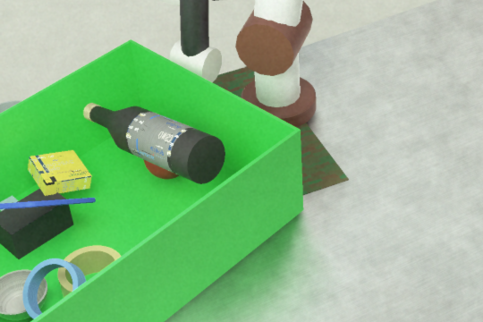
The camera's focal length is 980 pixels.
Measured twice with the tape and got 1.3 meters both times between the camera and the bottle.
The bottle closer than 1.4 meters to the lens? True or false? True
